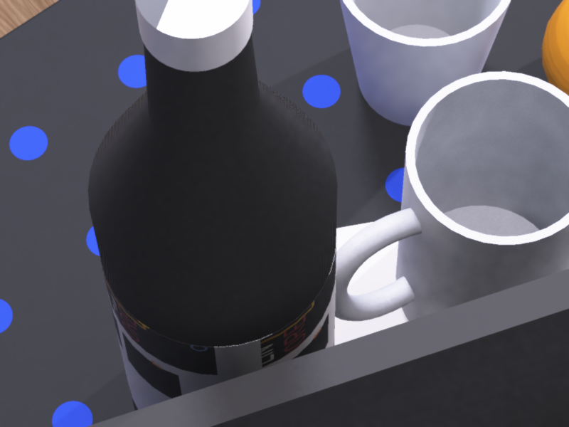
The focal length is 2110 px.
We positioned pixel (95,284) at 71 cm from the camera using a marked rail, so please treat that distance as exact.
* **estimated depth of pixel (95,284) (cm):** 71
